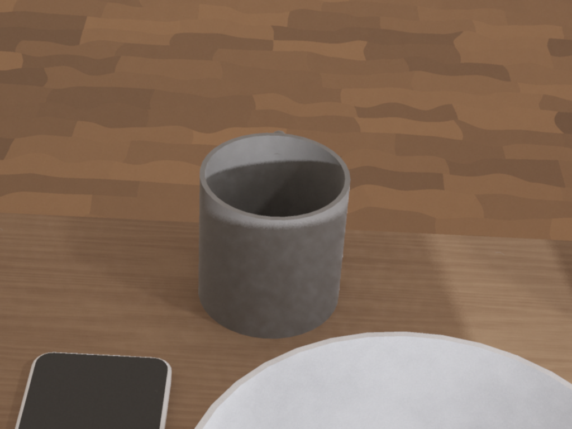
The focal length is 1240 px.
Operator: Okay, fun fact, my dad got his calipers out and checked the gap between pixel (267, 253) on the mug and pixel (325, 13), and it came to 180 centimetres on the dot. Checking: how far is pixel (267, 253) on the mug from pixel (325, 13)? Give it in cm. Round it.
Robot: 180 centimetres
